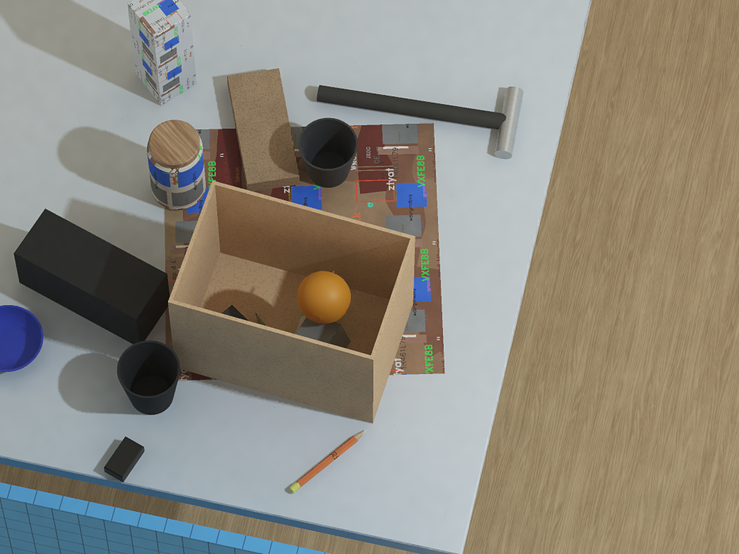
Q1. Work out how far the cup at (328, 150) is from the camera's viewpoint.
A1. about 538 cm

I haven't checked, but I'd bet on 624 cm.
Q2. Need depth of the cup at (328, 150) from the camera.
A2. about 538 cm

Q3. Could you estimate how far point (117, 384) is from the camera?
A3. about 522 cm

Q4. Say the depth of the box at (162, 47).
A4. about 527 cm

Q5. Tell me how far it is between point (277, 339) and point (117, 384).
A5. about 31 cm

